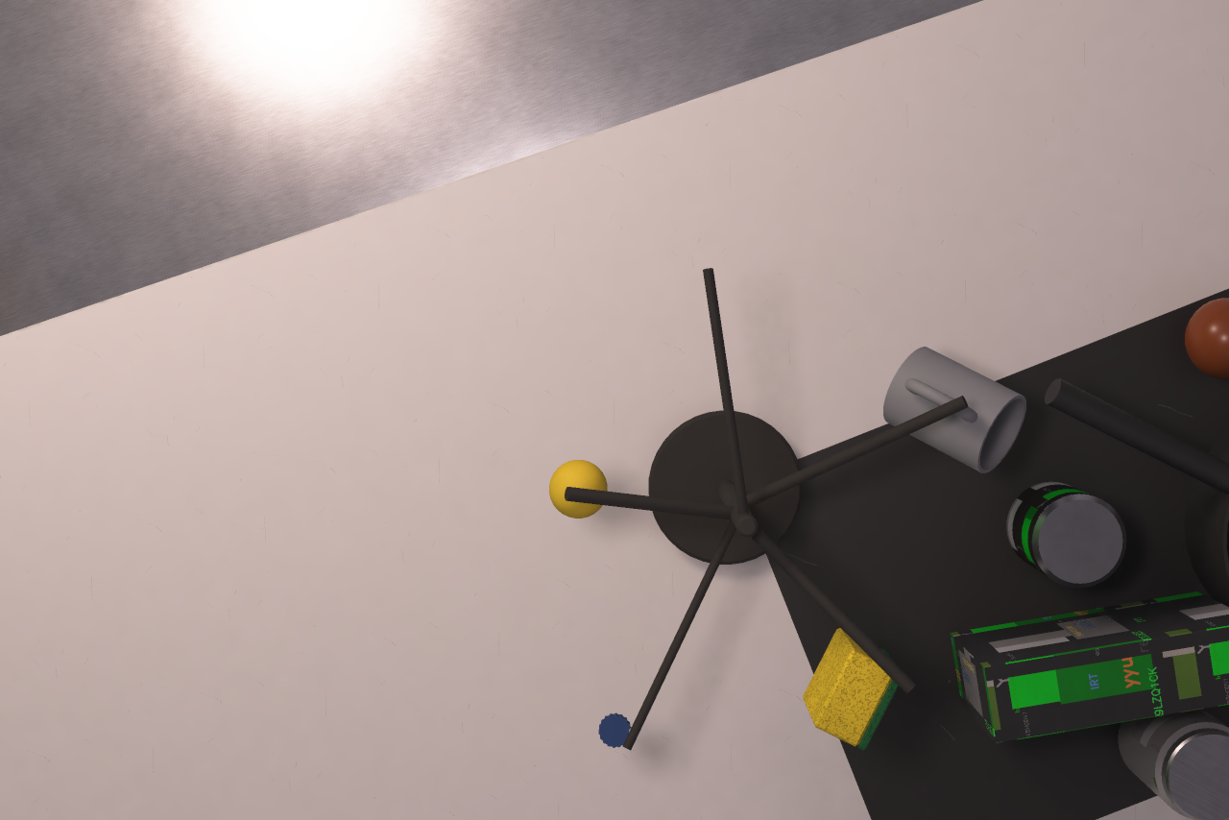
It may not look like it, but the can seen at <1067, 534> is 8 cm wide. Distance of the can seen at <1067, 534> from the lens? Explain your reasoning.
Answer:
Real span ≈ 8.0 cm (your figure)
Edge pixels: (1045, 574), (1086, 493)
Span in pixels = √((1086 - 1045)² + (574 - 493)²) = 91 px
Focal length ≈ 1970 px
Depth = focal length × real span / span in pixels = 1970 × 8.0 / 91 = 173.2 cm
